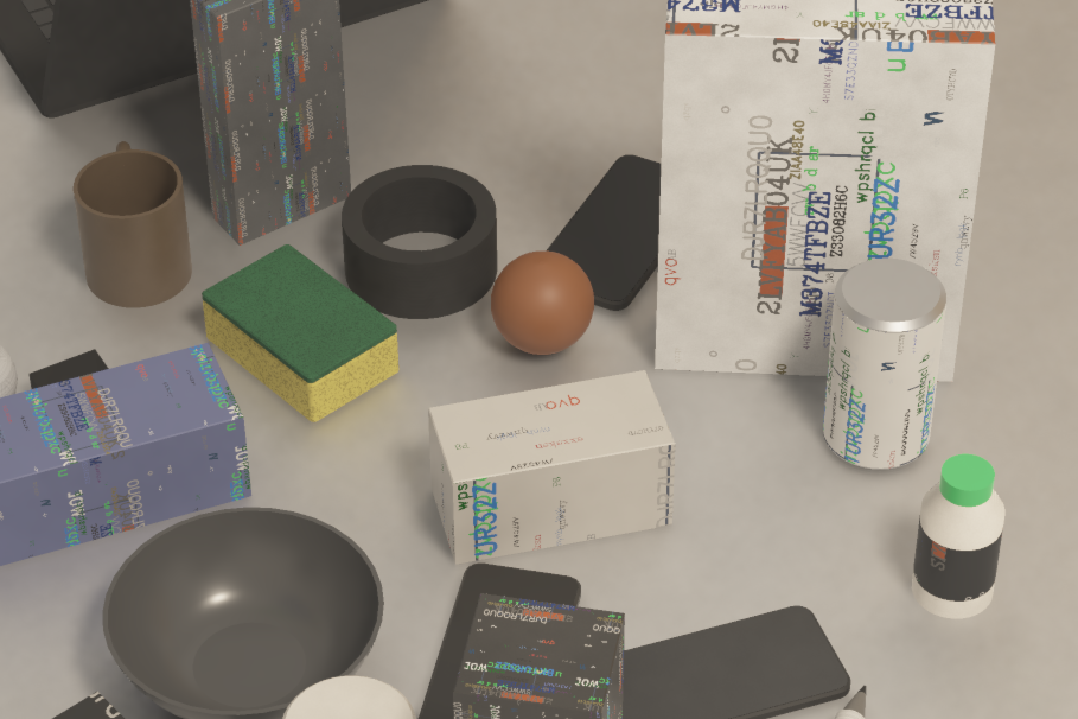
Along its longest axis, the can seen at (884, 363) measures 13 cm.
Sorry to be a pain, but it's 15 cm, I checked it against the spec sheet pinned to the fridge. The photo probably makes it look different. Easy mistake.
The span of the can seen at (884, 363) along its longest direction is 15 cm.
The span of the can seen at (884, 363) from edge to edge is 7 cm.
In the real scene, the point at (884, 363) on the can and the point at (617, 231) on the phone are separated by 32 cm, point to point.
